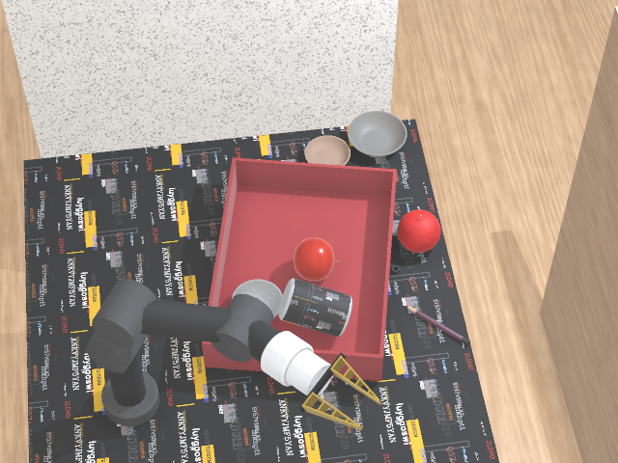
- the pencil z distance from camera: 2.34m.
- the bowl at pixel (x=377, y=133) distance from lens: 2.61m.
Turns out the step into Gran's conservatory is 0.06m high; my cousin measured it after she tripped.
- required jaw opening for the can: 0.07m.
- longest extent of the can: 0.12m.
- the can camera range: 2.27m.
